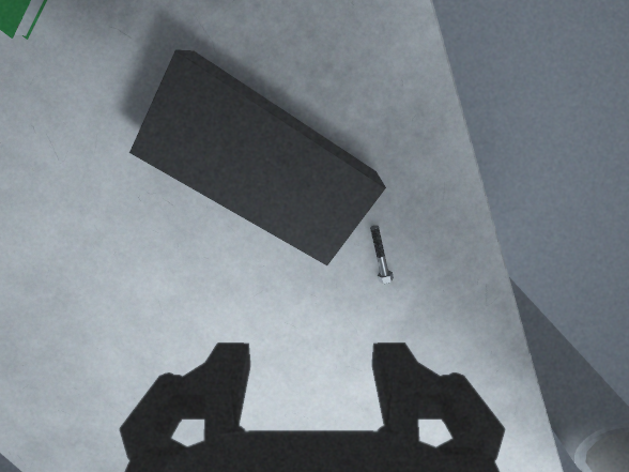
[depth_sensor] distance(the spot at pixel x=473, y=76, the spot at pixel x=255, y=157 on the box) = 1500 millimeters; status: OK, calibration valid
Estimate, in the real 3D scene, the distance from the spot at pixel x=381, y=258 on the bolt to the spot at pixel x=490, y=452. 363 millimeters
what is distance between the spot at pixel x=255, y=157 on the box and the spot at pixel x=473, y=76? 1500 millimeters
